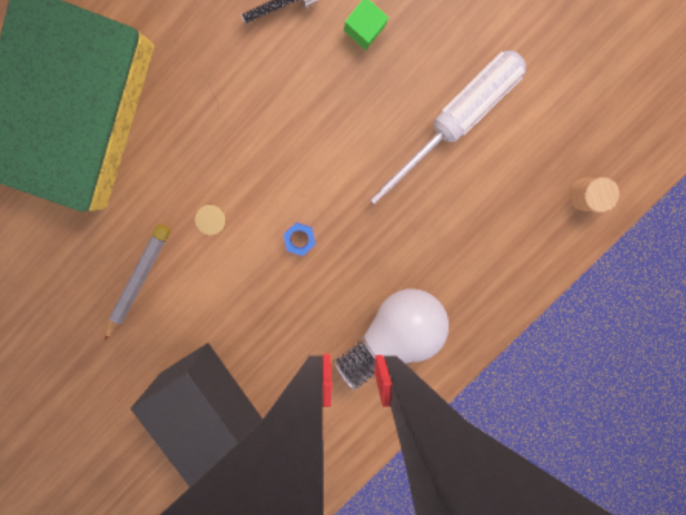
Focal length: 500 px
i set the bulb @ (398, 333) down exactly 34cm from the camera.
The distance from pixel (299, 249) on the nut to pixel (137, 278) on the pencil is 12.2cm.
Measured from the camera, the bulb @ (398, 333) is 34cm away.
